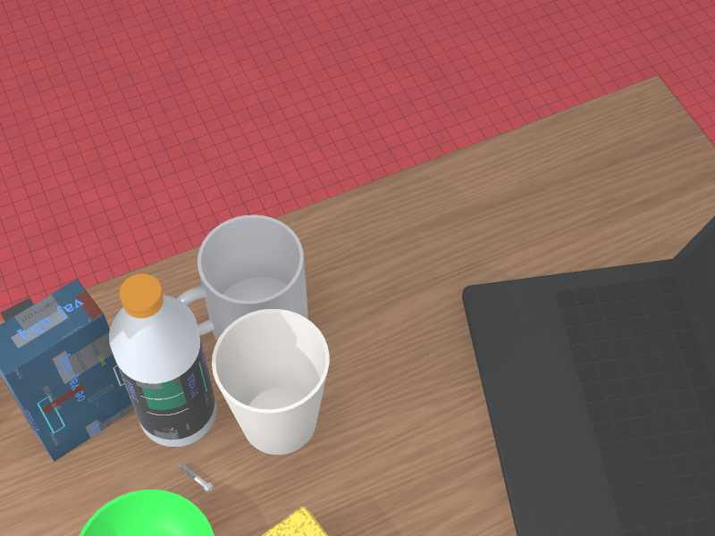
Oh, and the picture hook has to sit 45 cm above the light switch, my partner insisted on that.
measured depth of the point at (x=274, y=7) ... 232.9 cm
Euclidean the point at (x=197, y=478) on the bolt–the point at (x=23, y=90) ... 144.4 cm
